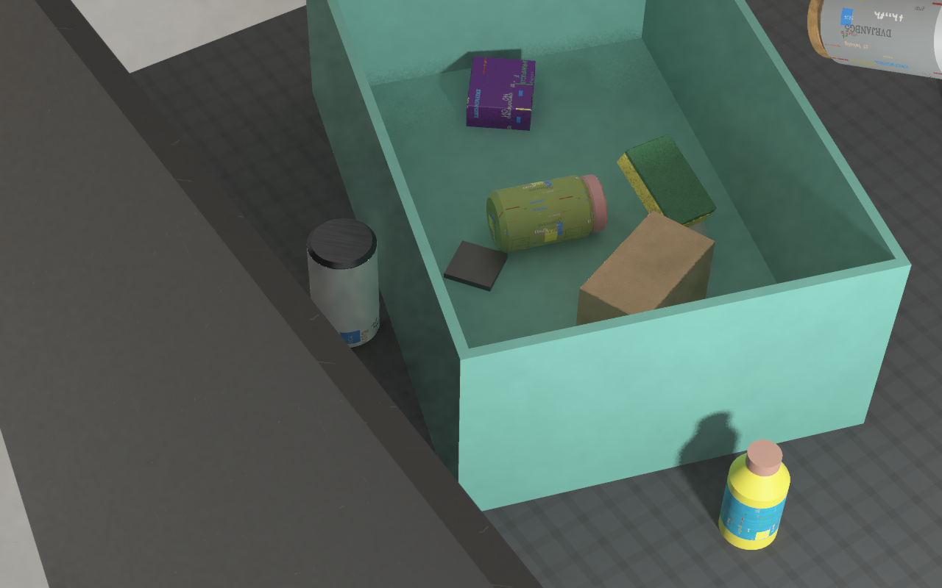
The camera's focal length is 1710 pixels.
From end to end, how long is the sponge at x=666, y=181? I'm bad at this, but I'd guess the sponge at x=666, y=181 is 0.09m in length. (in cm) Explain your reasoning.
Depth ≈ 171.2 cm
Endpoints: (640, 144), (692, 225)
Span in the image = √((692 − 640)² + (225 − 144)²) = 96 px
True span = depth × span in the image / focal length = 171.2 × 96 / 1710 = 9.6 cm
